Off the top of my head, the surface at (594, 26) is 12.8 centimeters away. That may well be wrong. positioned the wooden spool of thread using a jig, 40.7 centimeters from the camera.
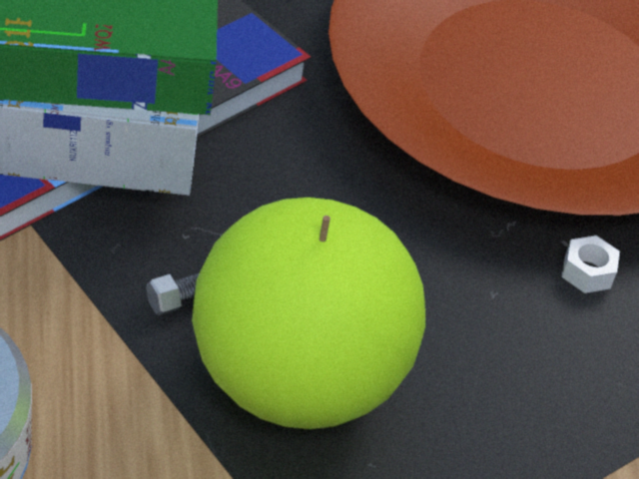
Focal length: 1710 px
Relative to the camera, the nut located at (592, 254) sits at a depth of 66.9 centimeters.
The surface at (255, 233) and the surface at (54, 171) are 11.2 centimeters apart.
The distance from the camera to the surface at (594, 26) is 76.8 centimeters.
